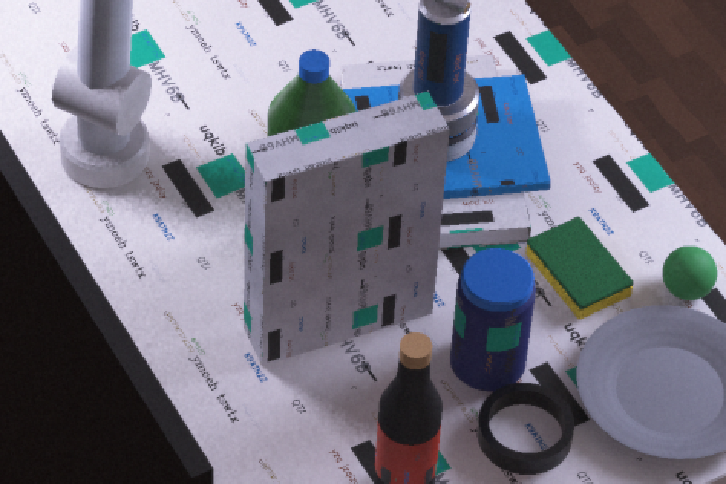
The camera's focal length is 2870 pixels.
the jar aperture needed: 0.08m
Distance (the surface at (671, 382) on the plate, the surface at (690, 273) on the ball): 0.12m
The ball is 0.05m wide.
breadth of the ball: 0.05m
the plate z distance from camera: 2.66m
